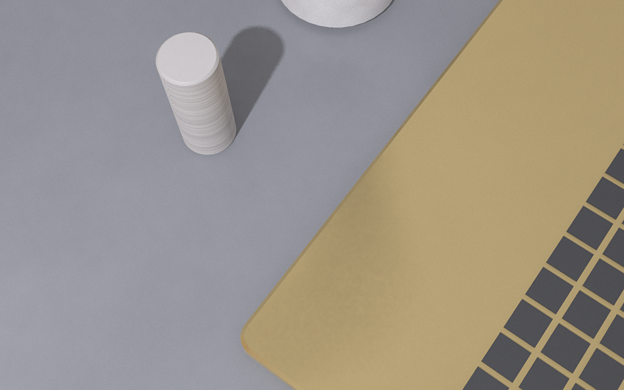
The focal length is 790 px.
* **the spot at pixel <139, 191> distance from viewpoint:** 40cm
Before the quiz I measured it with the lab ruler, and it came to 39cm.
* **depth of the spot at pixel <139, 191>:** 39cm
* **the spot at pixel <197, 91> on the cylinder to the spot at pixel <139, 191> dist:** 7cm
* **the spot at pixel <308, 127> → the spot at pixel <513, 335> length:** 14cm
